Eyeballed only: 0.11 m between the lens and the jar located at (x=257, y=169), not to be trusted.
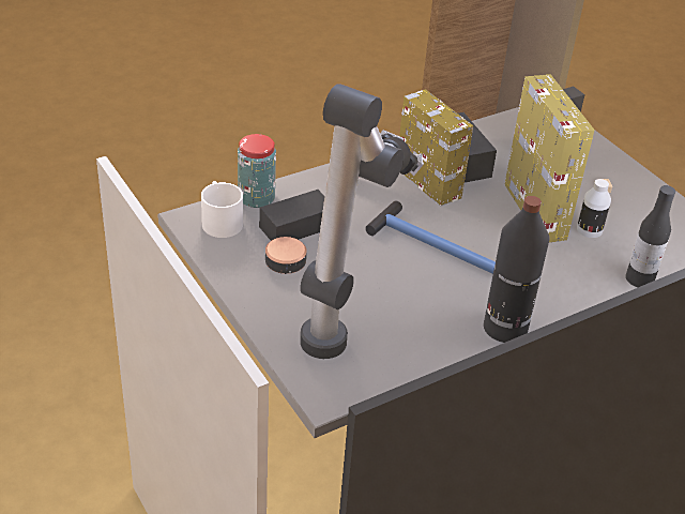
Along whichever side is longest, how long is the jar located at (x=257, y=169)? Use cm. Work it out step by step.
Distance from the camera ≈ 229.5 cm
Edge pixels: (256, 134), (256, 207)
Apparent size = 207 − 134 = 73 px
Focal length ≈ 1060 px
True size = distance from the camera × apparent size ÷ focal length = 229.5 × 73 ÷ 1060 = 15.8 cm
